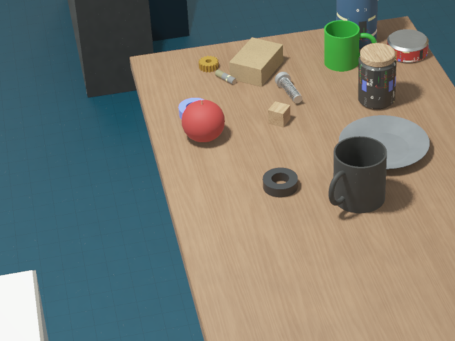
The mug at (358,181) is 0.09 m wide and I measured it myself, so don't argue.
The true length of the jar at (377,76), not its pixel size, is 0.12 m.
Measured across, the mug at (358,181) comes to 0.09 m.
